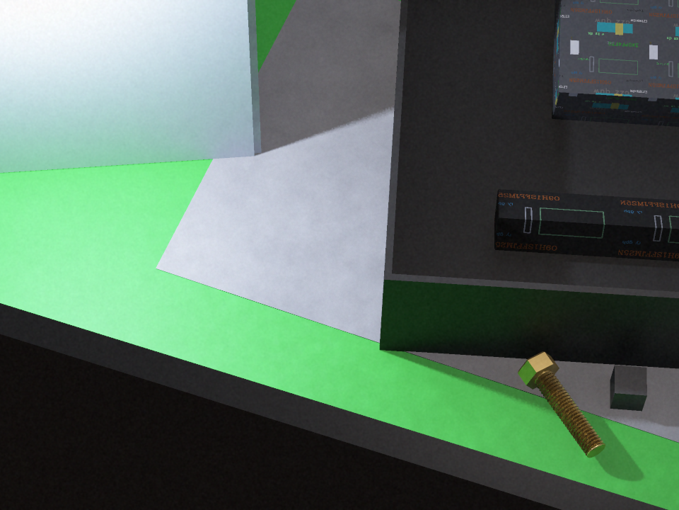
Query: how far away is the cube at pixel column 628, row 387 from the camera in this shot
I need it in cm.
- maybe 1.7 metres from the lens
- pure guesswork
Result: ~152.9 cm
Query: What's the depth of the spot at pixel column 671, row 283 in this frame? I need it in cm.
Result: ~162.2 cm
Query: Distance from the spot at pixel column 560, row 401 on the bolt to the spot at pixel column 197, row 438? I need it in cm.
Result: ~54.3 cm
